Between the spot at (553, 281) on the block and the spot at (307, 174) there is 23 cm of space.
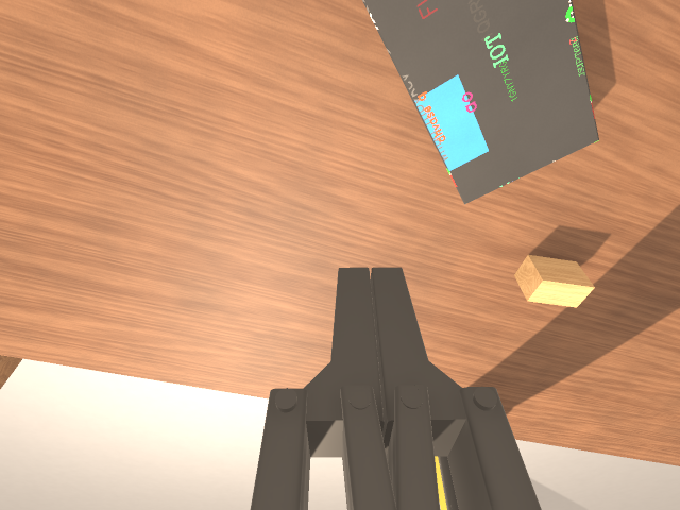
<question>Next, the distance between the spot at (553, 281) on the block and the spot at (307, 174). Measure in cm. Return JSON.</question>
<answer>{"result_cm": 23}</answer>
